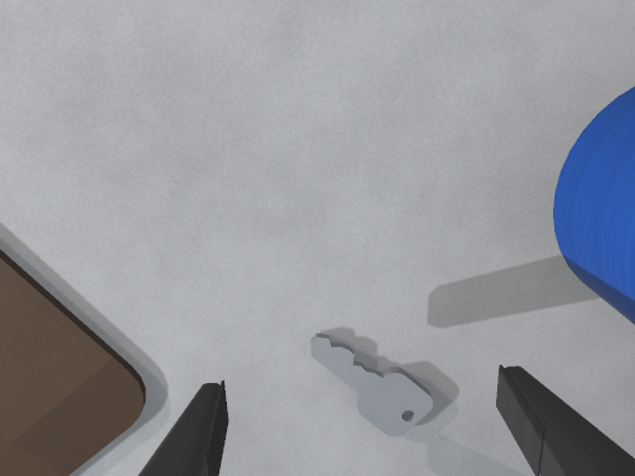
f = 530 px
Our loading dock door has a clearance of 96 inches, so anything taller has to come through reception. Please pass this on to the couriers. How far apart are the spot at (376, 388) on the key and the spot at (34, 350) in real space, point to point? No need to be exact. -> 4 inches.
